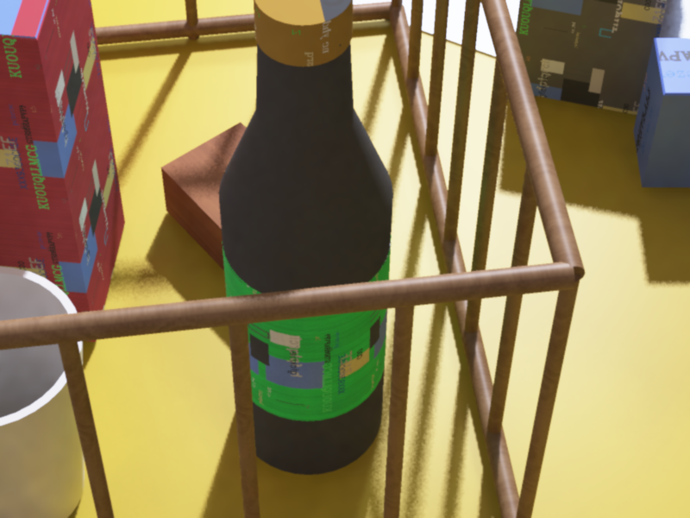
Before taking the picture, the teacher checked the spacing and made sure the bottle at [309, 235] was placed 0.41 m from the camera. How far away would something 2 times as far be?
Going by the figure you gave, it's 0.82 m.
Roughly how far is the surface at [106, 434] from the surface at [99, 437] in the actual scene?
It comes to 0.002 m.
